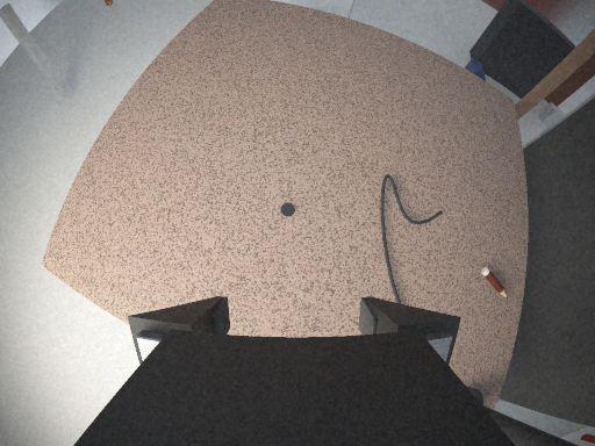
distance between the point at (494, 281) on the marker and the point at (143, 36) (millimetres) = 2430
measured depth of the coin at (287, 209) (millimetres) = 423
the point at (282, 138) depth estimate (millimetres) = 459
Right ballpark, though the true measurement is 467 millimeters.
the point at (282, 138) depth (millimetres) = 467
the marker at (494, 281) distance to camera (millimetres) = 417
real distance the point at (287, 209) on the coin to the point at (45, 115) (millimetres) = 2185
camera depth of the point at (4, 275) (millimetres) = 924
